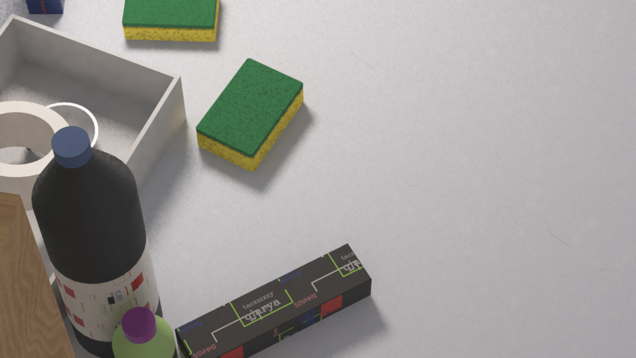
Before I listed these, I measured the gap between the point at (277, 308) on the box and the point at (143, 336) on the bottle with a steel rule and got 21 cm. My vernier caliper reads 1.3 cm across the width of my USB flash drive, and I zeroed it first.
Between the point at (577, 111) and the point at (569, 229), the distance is 19 cm.
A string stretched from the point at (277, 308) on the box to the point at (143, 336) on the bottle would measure 21 cm.
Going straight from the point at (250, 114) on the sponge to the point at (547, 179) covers 41 cm.
